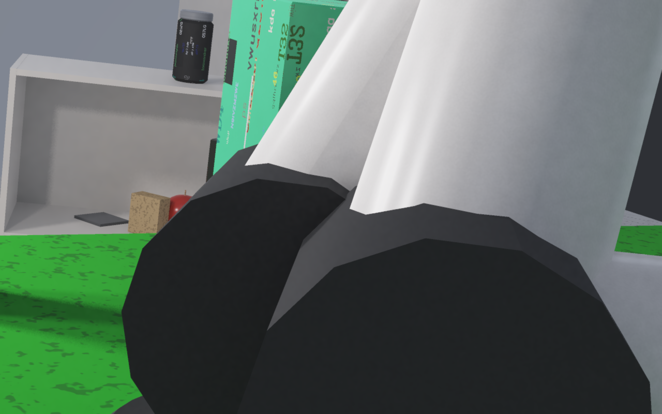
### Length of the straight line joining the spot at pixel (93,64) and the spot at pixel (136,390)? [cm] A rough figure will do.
Approximately 178 centimeters.

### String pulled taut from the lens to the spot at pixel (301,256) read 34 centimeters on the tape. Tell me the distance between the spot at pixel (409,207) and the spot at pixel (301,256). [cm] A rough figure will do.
Straight line: 4 centimeters.

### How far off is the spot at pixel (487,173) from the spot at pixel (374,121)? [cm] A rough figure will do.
Straight line: 8 centimeters.

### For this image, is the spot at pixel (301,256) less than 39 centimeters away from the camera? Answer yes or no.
Yes.

